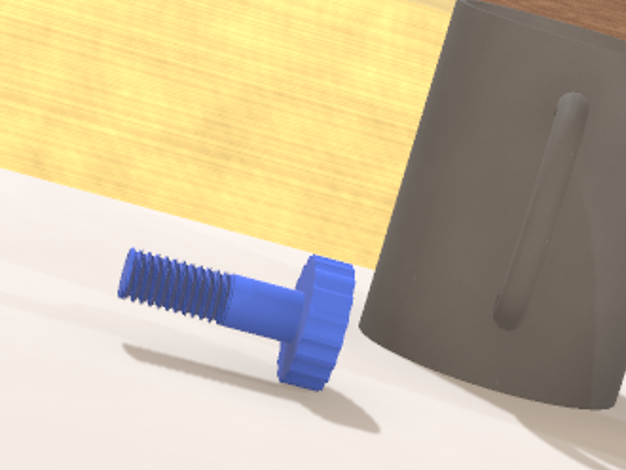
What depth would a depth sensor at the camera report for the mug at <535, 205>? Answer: roughly 86.3 cm
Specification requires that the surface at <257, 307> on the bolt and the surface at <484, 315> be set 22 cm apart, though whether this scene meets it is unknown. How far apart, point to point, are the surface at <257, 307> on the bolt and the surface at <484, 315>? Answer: roughly 11.5 cm
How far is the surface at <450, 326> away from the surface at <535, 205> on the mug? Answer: roughly 6.4 cm
